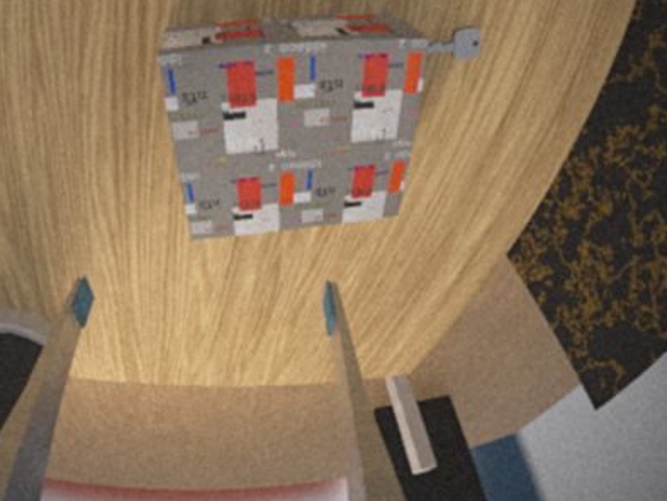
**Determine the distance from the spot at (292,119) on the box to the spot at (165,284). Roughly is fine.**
approximately 19 centimeters

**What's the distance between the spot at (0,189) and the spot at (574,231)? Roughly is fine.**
approximately 80 centimeters

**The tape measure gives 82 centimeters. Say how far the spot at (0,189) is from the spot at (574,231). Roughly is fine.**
82 centimeters

